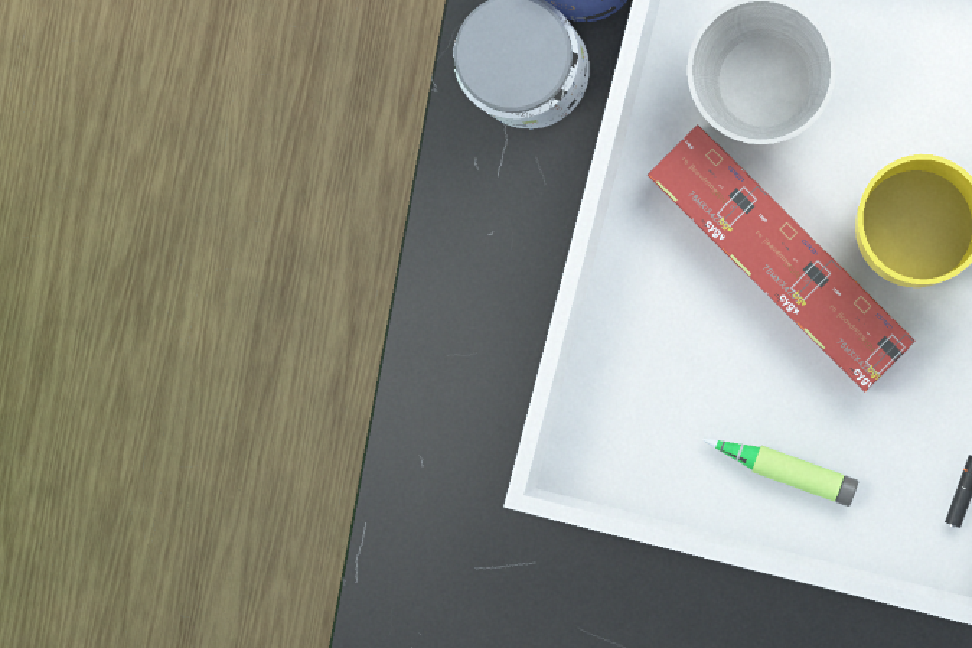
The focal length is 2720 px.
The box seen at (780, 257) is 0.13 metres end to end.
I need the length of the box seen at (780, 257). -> 0.13 metres end to end.
